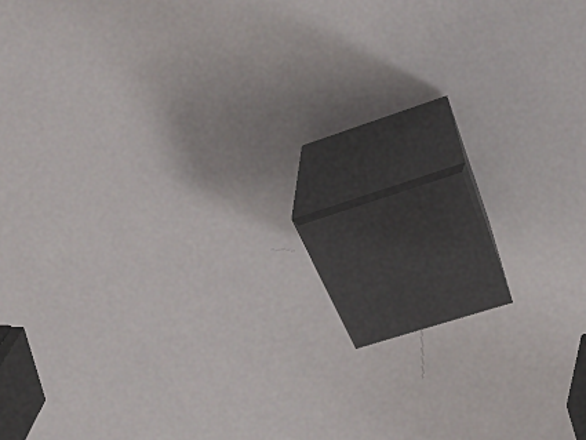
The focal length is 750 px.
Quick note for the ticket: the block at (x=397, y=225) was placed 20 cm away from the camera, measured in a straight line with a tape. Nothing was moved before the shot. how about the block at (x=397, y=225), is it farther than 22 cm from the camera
No.
